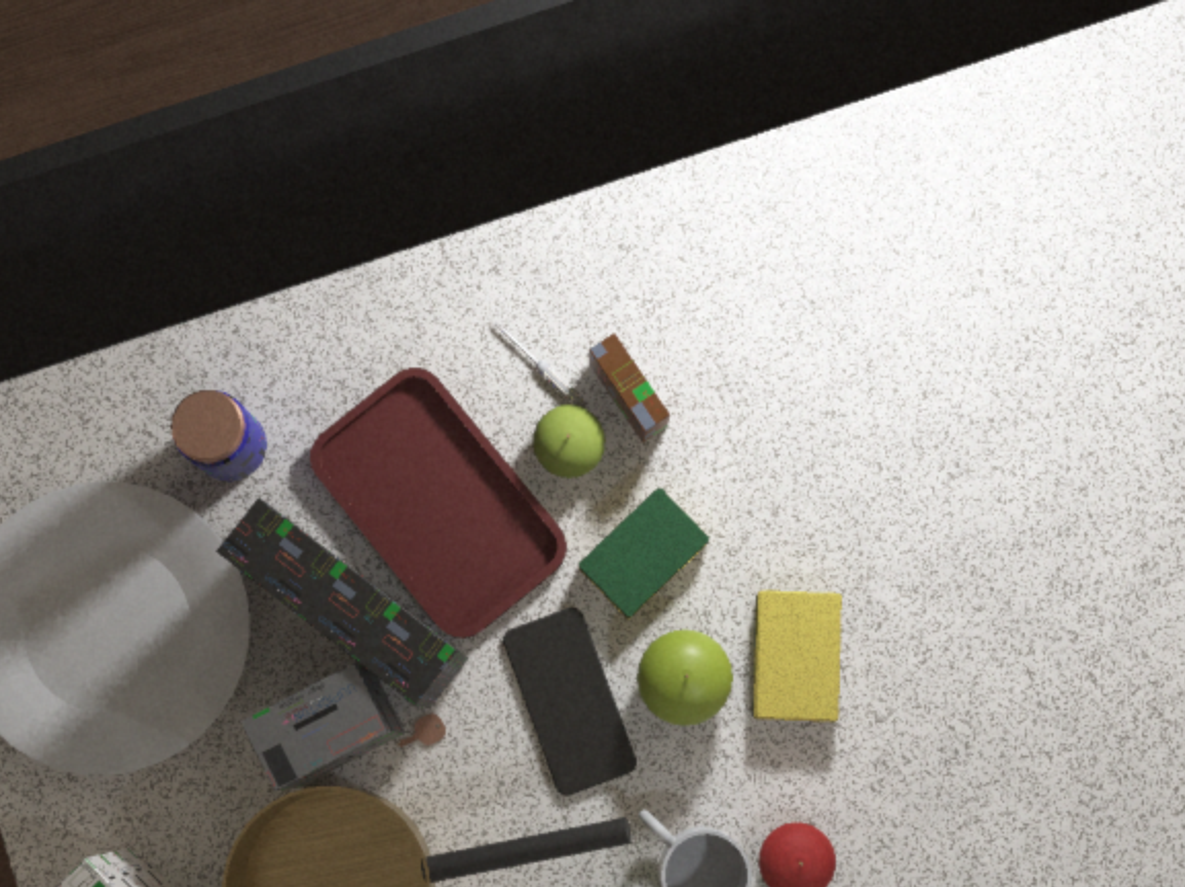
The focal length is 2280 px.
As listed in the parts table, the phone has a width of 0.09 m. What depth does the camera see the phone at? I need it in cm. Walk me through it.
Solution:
Physical span = 9.0 cm (your figure)
Opposite edges: (531, 715), (608, 686)
Apparent span = √((608 - 531)² + (715 - 686)²) = 82 px
Distance from the camera = focal length × physical span / apparent span = 2280 × 9.0 / 82 = 250.2 cm
